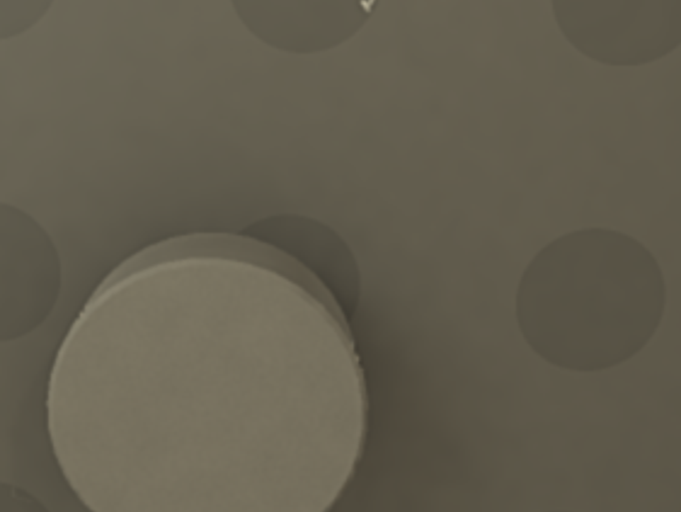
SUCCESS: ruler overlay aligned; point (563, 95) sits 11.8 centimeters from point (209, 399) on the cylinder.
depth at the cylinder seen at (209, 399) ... 25.3 centimeters
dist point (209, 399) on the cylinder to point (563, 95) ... 11.8 centimeters
